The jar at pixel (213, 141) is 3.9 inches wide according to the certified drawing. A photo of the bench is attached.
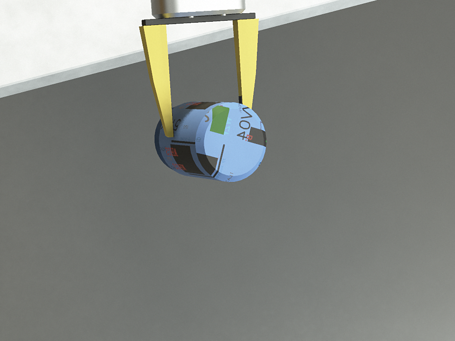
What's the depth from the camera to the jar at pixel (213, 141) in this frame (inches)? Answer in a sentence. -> Relative to the camera, the jar at pixel (213, 141) sits at a depth of 63.2 inches.
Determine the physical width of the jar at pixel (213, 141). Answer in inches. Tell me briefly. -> Edge to edge, the jar at pixel (213, 141) spans 3.9 inches.
